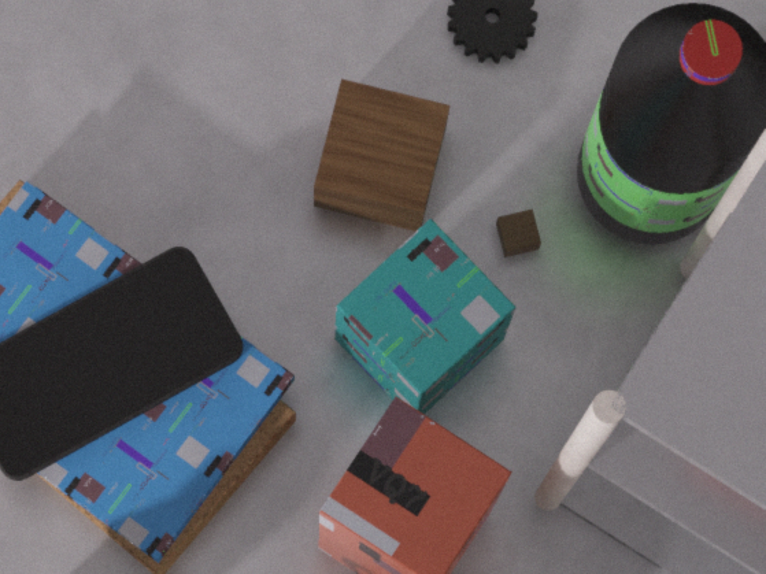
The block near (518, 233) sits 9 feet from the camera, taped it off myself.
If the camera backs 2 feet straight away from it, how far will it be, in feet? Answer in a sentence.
That would be 11 feet.
